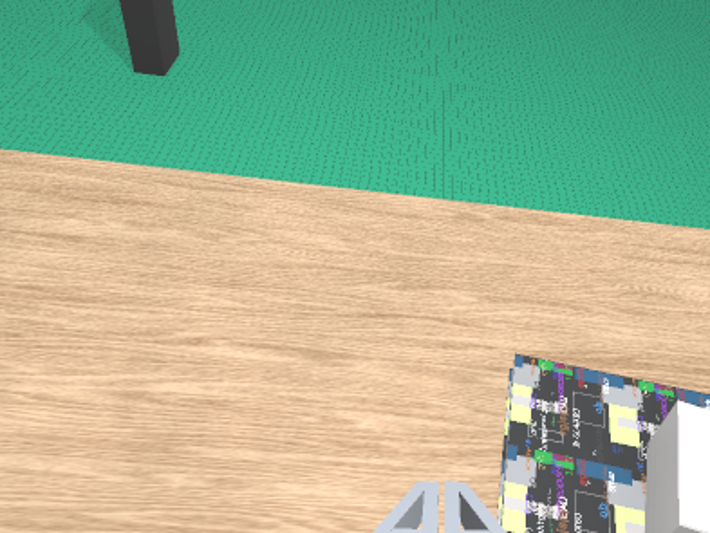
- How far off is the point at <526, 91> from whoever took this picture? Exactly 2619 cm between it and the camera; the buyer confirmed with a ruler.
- Roughly 2619 mm. The 2619 cm figure must have the wrong number or unit.
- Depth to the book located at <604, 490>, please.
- approx. 347 mm
